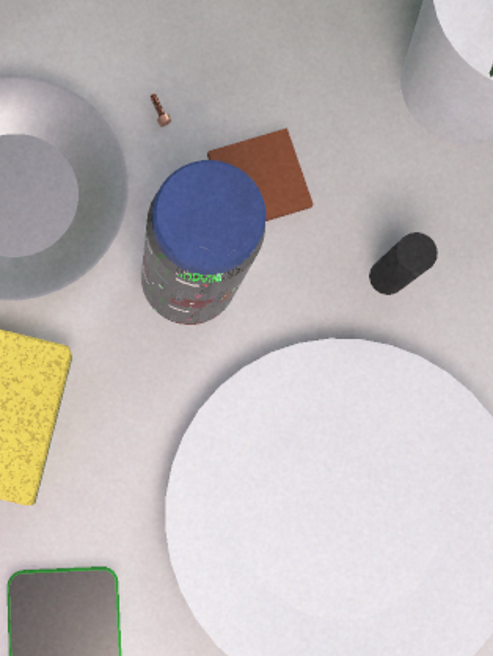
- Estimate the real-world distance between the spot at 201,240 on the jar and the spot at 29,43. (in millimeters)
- About 266 millimeters
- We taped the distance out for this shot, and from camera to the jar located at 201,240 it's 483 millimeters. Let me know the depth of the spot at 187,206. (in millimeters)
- About 486 millimeters
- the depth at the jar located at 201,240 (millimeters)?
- 483 millimeters
